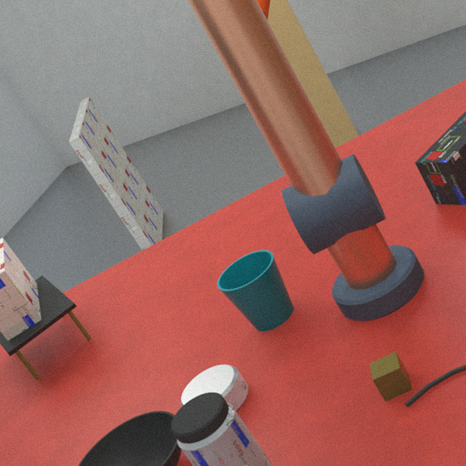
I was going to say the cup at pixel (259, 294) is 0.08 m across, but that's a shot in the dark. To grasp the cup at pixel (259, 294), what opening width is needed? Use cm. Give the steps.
Distance ≈ 140.9 cm
Edge pixels: (239, 310), (279, 272)
Span in pixels = √((279 - 239)² + (310 - 272)²) = 55 px
Focal length ≈ 1030 px
Real span = distance · span in pixels / focal length = 140.9 · 55 / 1030 = 7.5 cm
